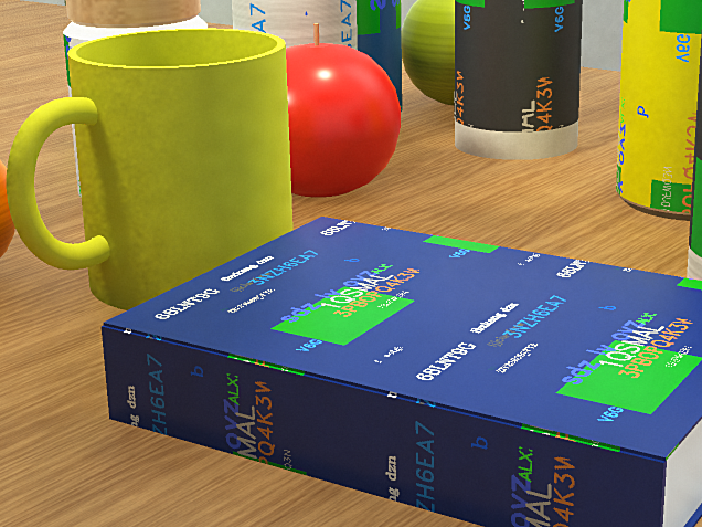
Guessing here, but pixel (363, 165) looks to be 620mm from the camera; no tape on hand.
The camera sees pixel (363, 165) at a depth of 635mm.
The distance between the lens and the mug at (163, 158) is 498mm.
